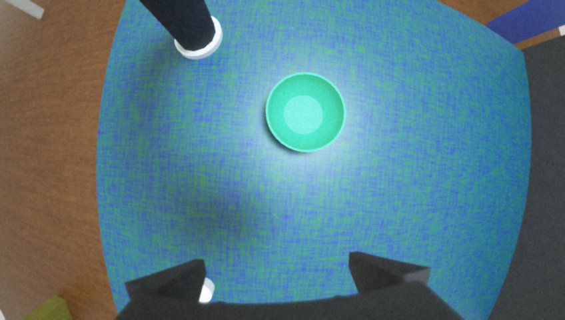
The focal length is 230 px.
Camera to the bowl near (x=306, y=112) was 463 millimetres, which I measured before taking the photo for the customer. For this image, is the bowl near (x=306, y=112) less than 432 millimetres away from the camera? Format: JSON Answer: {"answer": false}
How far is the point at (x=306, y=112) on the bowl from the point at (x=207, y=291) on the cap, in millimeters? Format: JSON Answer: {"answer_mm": 442}
